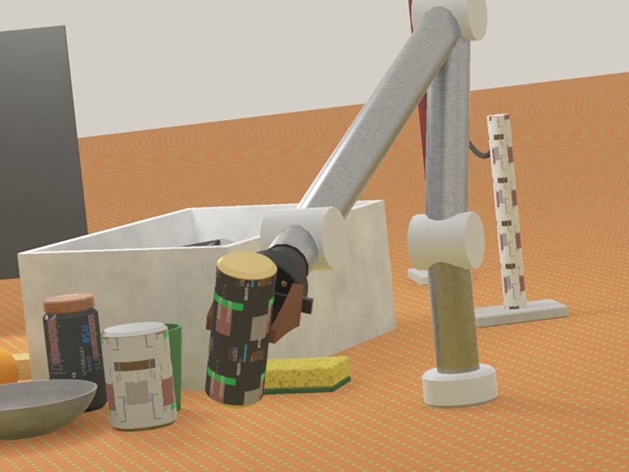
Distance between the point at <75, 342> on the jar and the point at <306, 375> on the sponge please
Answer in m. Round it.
0.3 m
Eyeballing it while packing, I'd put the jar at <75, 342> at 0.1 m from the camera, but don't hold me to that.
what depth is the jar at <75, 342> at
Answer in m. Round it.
2.8 m
